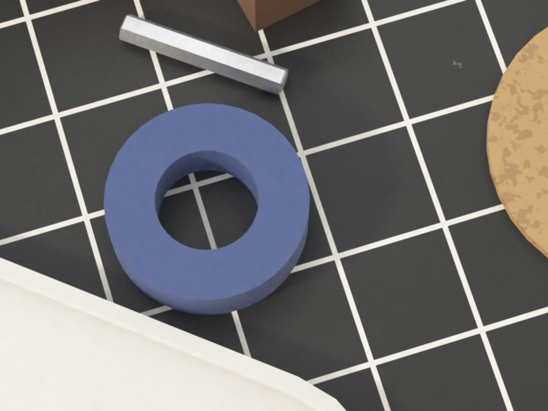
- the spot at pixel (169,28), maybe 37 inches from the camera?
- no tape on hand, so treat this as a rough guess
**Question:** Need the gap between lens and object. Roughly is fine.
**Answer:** Maybe 22 inches.

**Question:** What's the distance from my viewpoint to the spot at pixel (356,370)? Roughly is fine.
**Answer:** Approximately 21 inches.

